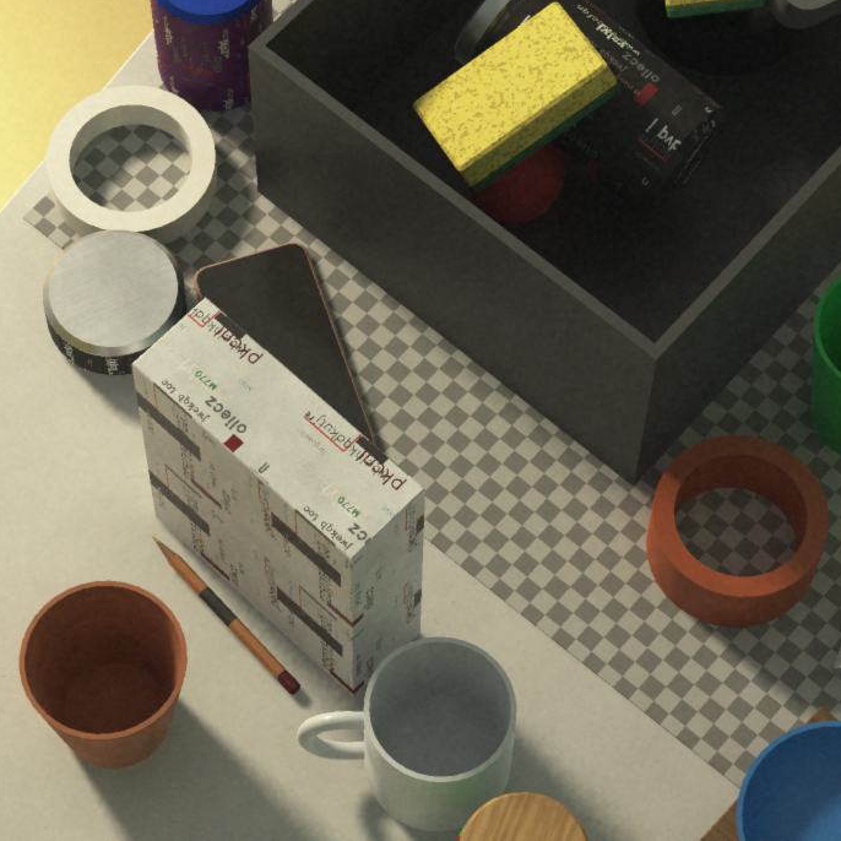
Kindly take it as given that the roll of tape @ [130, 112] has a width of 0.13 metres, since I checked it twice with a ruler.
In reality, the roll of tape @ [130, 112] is 0.13 metres wide.
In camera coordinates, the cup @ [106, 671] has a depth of 2.21 metres.
